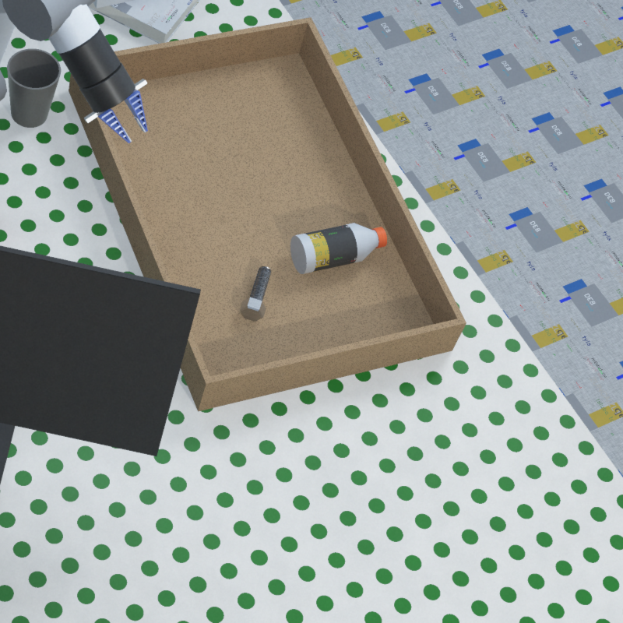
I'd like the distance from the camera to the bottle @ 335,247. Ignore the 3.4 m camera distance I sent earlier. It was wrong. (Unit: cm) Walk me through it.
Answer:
True size ≈ 14.8 cm
Opposite edges: (291, 256), (386, 235)
Size in the image = √((386 − 291)² + (256 − 235)²) = 97 px
Focal length ≈ 1750 px
Depth = focal length × true size / size in the image = 1750 × 14.8 / 97 = 267.0 cm
